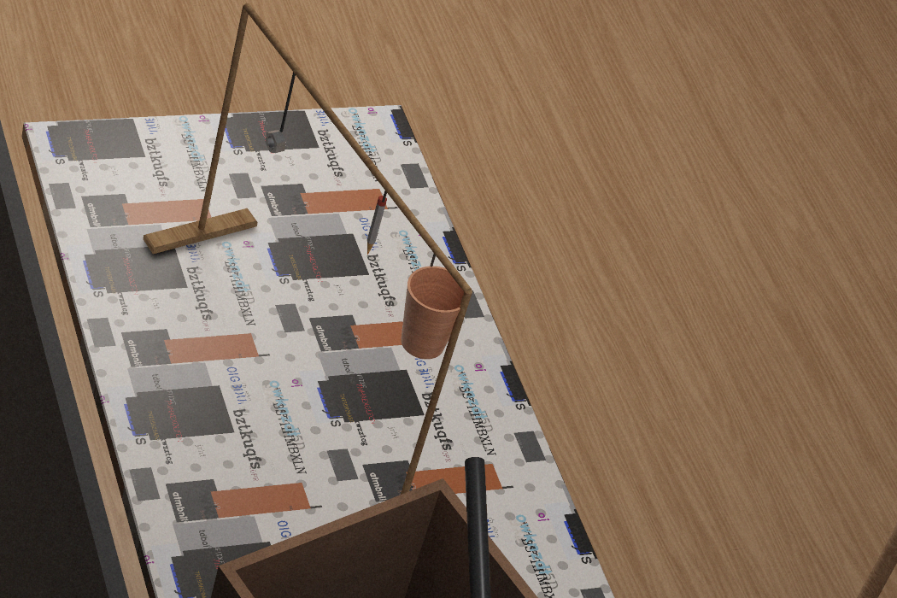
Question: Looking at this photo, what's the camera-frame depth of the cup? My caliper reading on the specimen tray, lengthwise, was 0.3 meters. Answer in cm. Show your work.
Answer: True span ≈ 10.7 cm
Edge pixels: (426, 359), (438, 266)
Span in pixels = √((438 - 426)² + (359 - 266)²) = 94 px
Focal length ≈ 2440 px
Depth = focal length · true span / span in pixels = 2440 · 10.7 / 94 = 277.7 cm
